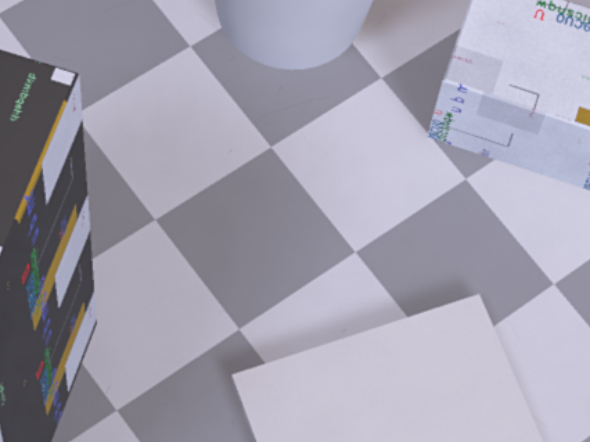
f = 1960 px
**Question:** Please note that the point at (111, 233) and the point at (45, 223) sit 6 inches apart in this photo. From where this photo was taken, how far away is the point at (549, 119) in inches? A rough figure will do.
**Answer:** It's 25 inches away.

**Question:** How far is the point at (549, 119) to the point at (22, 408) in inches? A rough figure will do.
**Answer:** I get 8 inches.

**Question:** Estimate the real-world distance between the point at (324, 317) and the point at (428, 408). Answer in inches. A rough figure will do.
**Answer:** I get 2 inches.

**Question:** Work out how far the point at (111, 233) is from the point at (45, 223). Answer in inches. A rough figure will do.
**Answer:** I get 6 inches.

